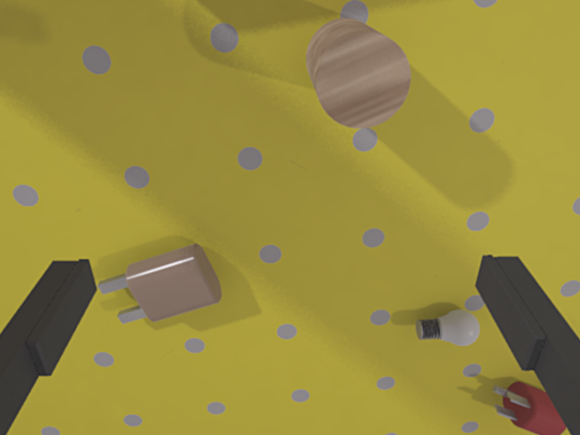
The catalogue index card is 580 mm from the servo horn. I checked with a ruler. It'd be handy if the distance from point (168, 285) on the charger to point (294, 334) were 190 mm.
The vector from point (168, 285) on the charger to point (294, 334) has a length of 88 mm.
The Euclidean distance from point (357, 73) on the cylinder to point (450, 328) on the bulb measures 169 mm.
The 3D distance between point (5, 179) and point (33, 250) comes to 42 mm.
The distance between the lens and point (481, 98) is 218 mm.
